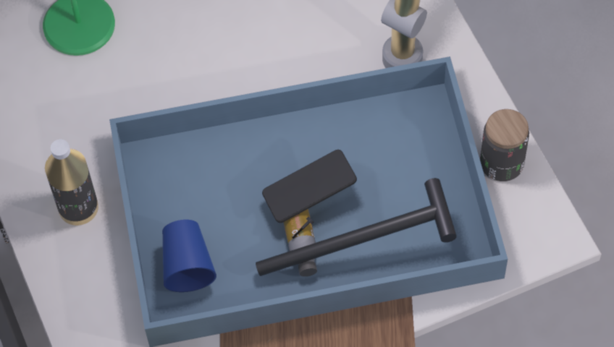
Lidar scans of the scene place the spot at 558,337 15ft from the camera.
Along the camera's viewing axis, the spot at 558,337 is 15ft out.
